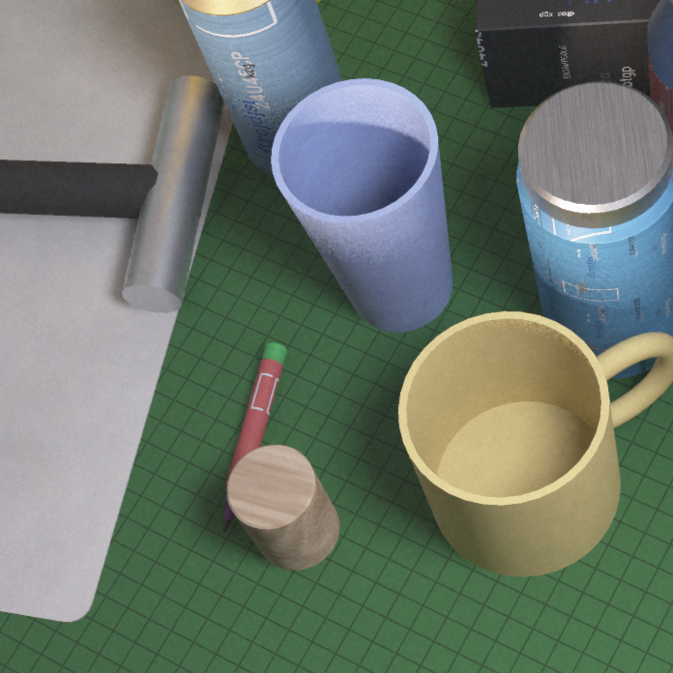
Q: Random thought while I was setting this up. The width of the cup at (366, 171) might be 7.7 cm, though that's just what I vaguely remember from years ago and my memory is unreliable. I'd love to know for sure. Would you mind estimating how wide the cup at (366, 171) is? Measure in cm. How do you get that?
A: Depth ≈ 67.8 cm
Edge pixels: (314, 243), (440, 163)
Span in pixels = √((440 − 314)² + (243 − 163)²) = 149 px
Focal length ≈ 1740 px
Actual span = depth × span in pixels / focal length = 67.8 × 149 / 1740 = 5.8 cm
